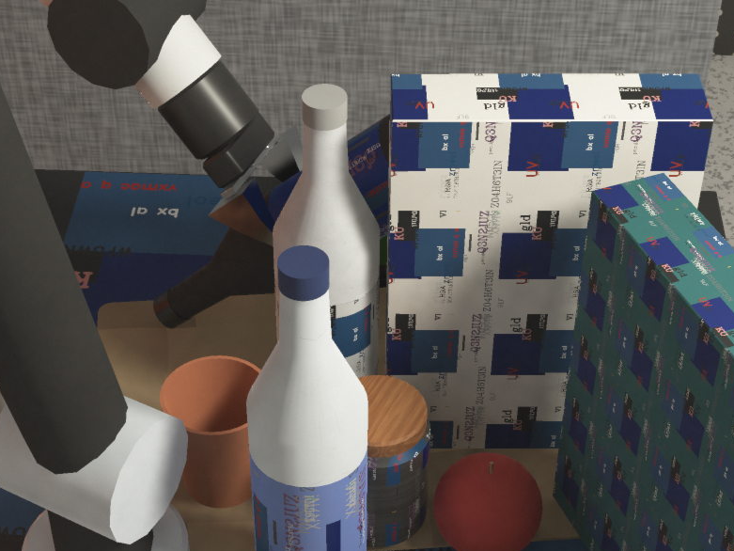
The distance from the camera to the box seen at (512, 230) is 103.9 cm.
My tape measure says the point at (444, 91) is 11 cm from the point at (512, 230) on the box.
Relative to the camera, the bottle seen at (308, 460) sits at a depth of 95.4 cm.
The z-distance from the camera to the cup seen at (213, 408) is 117 cm.
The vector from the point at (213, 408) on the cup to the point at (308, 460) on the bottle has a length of 23.1 cm.
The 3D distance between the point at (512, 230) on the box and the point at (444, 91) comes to 11 cm.
